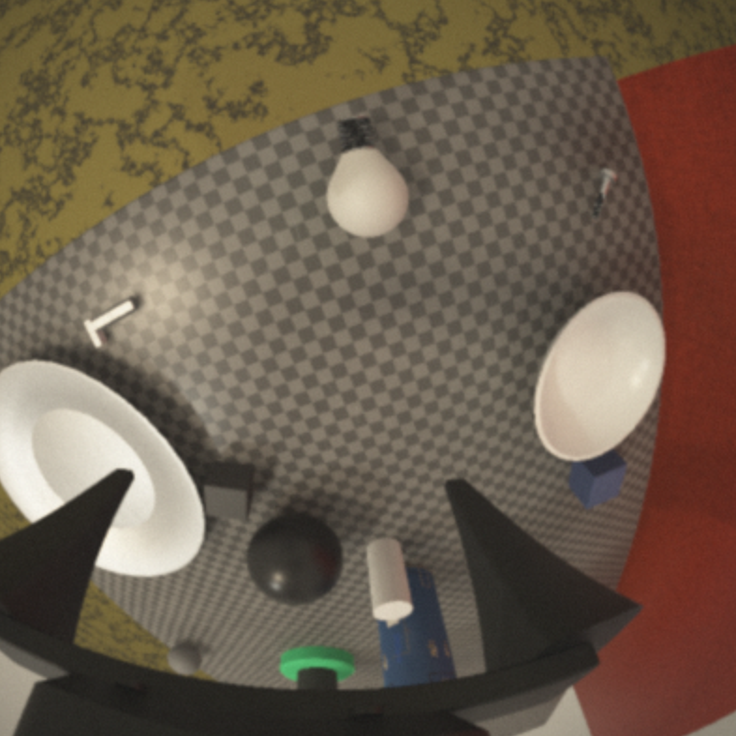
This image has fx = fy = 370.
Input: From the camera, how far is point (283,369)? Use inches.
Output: 8.3 inches
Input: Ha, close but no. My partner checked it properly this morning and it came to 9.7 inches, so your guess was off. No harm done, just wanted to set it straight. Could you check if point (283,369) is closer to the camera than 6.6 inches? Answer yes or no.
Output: no
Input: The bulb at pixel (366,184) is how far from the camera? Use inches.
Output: 6.6 inches
